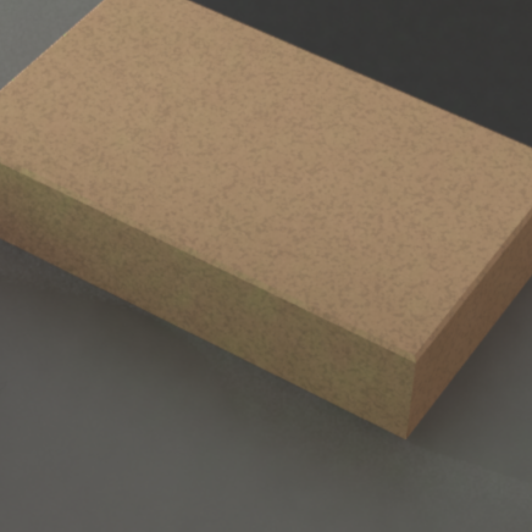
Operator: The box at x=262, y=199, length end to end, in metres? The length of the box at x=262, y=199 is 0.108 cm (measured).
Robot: About 0.108 m, going by the photo. Is 0.108 cm a typo?
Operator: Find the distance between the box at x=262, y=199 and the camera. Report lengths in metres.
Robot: 0.392 m
